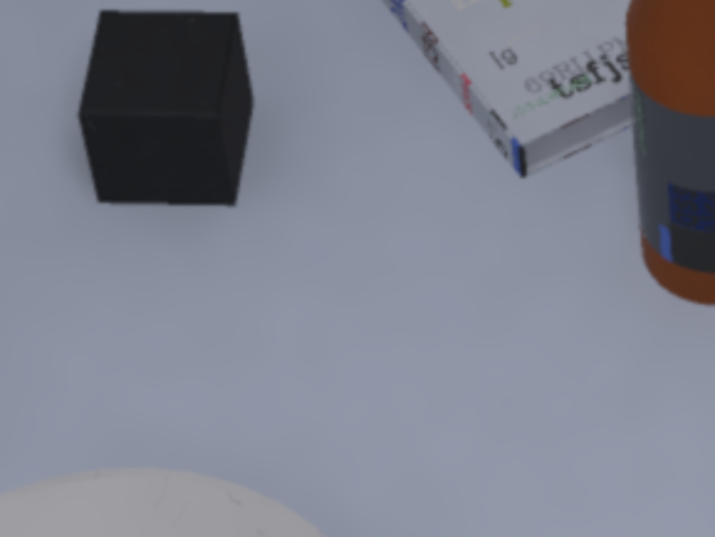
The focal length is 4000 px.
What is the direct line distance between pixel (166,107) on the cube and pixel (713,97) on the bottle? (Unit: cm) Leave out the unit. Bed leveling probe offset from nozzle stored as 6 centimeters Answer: 17.4
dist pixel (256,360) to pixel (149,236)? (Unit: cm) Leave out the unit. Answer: 6
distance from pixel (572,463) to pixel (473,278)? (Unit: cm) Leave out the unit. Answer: 7.5
